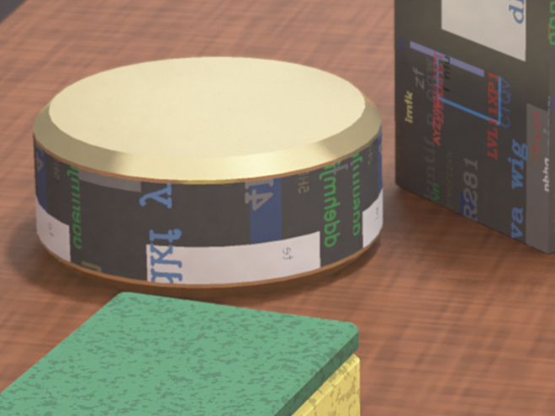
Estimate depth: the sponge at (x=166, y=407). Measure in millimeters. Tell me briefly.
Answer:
The distance from the camera to the sponge at (x=166, y=407) is 740 mm.
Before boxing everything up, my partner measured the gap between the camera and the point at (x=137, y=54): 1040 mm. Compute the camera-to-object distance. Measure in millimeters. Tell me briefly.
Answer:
The point at (x=137, y=54) has a depth from the camera of 1040 mm.
